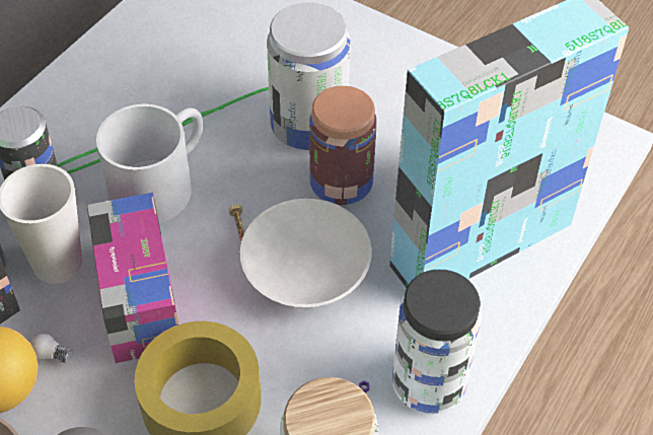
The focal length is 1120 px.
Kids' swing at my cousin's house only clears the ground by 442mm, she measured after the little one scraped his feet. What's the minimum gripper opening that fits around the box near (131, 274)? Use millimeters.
About 62mm.

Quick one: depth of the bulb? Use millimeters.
About 1035mm.

